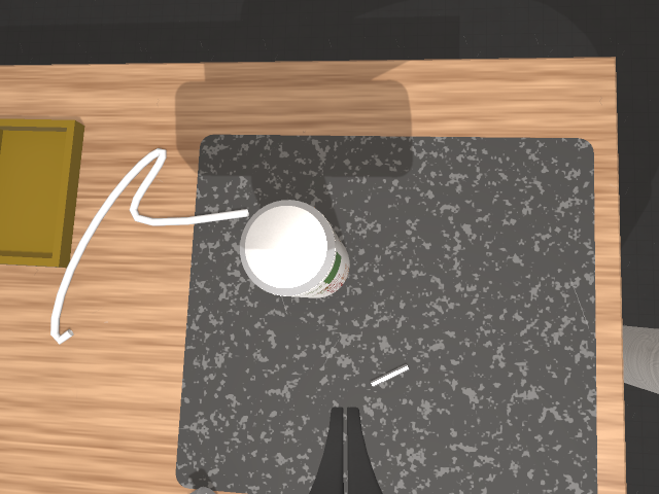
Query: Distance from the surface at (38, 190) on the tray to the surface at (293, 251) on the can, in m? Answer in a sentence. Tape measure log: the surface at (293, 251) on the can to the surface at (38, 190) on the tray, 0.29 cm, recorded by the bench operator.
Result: 0.29 cm can't be right. It looks like about 0.287 metres.
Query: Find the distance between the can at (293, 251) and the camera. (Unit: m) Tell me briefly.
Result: Approximately 0.269 metres.
